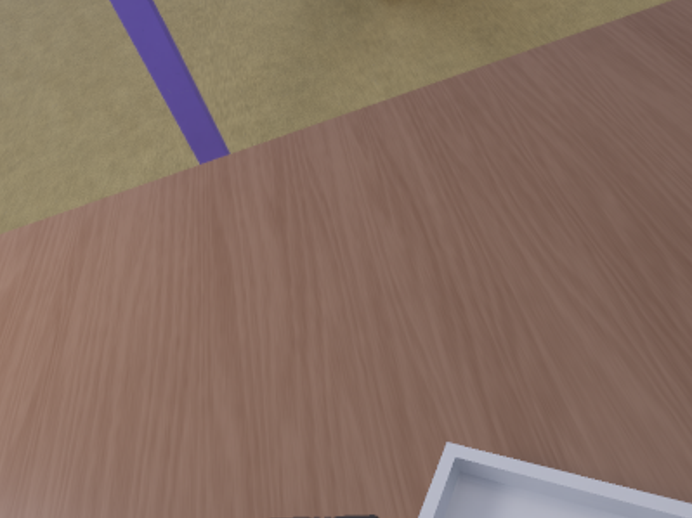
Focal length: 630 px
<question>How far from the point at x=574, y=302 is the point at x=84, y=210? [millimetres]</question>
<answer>387 mm.</answer>
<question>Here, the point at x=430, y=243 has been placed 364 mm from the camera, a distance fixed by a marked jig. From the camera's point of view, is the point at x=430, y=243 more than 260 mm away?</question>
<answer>Yes.</answer>
